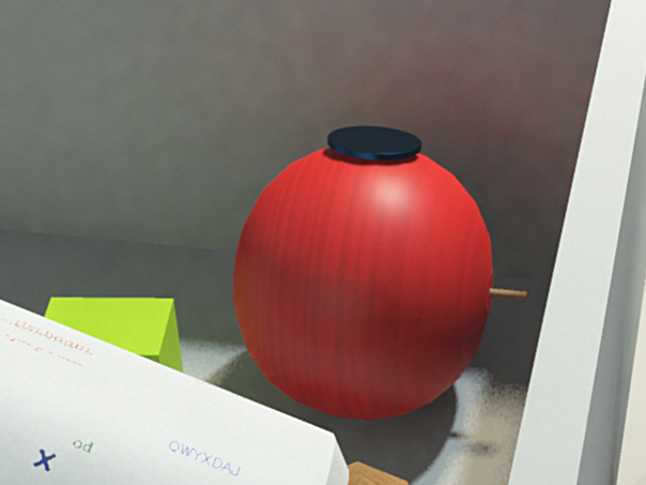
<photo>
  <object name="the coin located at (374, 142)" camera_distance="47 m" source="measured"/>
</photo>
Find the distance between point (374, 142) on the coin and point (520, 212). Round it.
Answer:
around 8 cm
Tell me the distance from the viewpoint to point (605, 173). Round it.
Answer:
around 38 cm
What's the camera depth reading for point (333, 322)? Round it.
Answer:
around 45 cm
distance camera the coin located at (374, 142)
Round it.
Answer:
About 47 cm, going by the photo. Is 47 m a typo?
